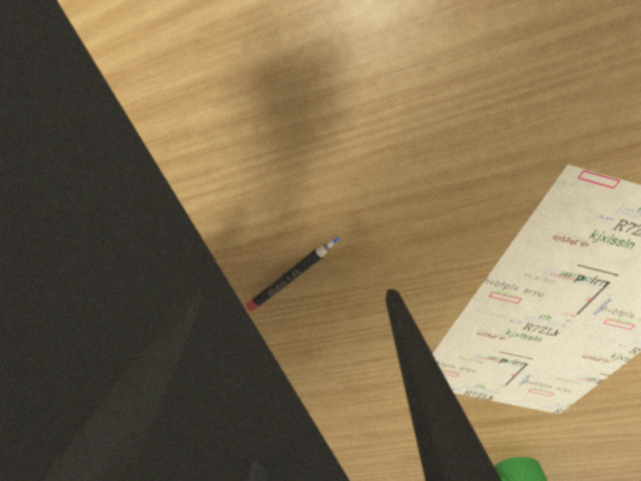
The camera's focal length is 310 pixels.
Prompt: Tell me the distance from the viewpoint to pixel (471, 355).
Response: Maybe 36.1 cm.

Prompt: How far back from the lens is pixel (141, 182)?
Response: 121.7 cm, roughly.

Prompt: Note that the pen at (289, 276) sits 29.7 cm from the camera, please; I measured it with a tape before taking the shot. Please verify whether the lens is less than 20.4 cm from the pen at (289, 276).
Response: no

